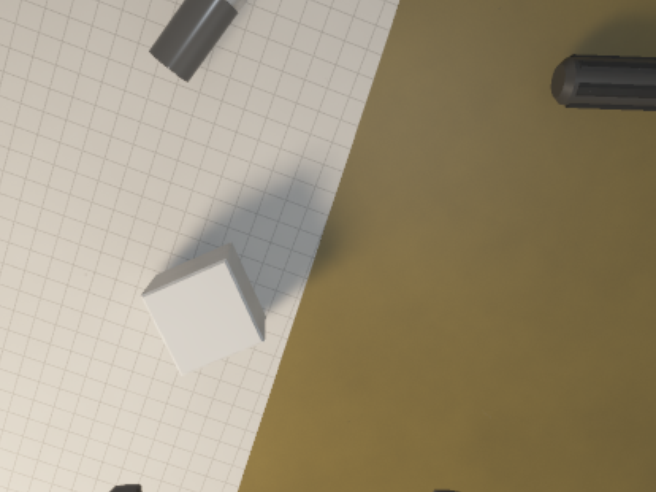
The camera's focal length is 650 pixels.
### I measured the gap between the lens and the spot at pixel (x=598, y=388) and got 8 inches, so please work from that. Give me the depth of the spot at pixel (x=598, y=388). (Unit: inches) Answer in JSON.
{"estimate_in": 8}

